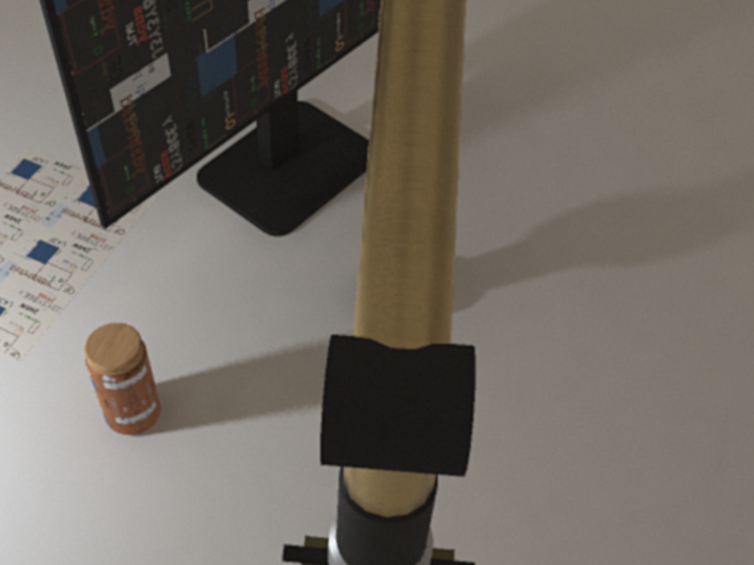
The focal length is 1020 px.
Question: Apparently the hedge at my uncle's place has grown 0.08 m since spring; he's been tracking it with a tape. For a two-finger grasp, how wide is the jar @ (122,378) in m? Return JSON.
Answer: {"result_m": 0.06}

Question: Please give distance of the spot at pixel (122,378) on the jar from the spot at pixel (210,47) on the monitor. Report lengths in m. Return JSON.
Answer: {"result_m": 0.38}

